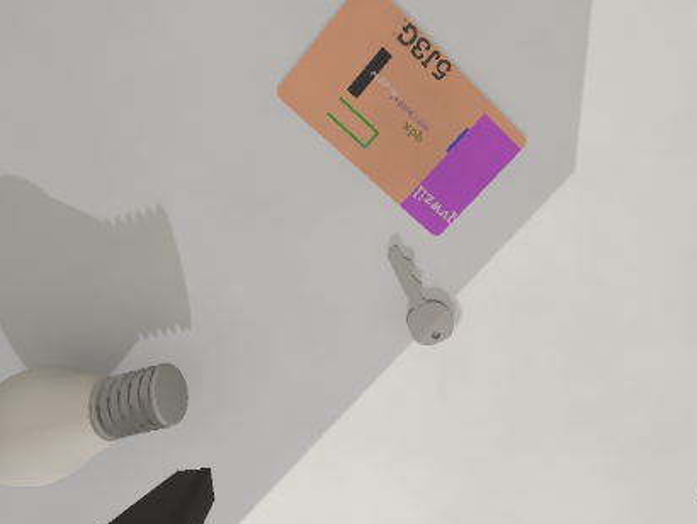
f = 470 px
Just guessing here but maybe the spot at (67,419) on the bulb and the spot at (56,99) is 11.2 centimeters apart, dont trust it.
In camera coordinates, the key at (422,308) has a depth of 20.4 centimeters.
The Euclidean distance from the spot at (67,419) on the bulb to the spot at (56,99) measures 12 centimeters.
